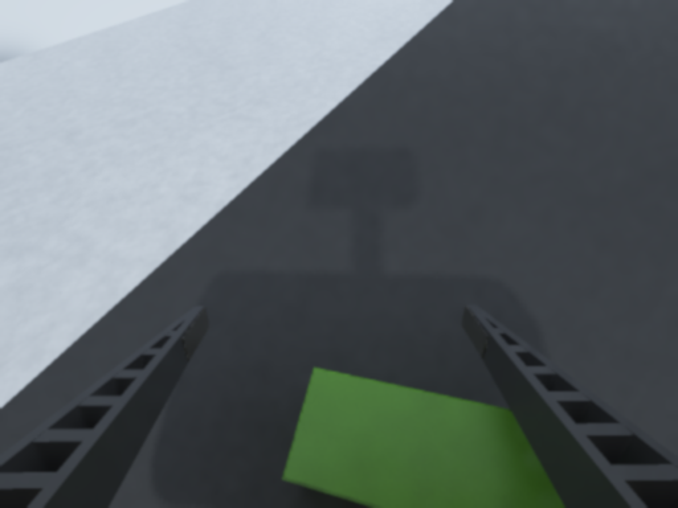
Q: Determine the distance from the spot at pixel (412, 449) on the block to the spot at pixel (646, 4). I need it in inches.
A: About 27.5 in.
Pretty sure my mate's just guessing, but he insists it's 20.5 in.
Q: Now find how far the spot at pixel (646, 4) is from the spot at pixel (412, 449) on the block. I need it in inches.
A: About 27.5 in.
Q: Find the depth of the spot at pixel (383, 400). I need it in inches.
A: About 4 in.
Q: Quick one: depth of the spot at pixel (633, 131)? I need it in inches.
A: About 9.4 in.
